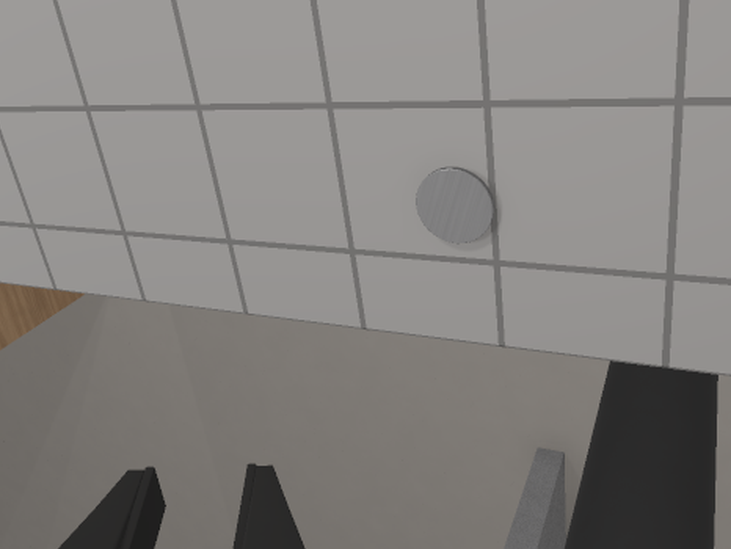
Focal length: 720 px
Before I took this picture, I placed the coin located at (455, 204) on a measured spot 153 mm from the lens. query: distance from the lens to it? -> 153 mm.
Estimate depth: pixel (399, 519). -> Depth: 1298 mm.
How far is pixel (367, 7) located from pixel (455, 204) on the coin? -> Straight line: 45 mm.
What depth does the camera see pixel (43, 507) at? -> It's 1836 mm away.
